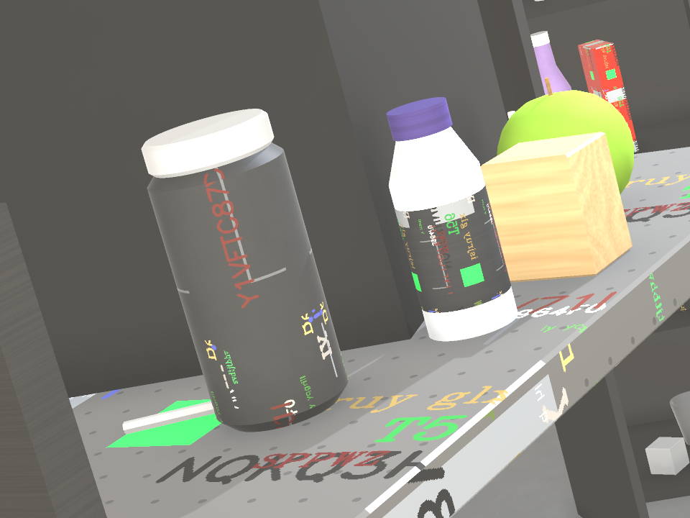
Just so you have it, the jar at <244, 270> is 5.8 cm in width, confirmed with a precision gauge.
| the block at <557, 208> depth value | 85.2 cm. |
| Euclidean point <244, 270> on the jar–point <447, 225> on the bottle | 10.6 cm. |
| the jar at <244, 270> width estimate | 5.8 cm. |
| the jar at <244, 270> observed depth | 74 cm. |
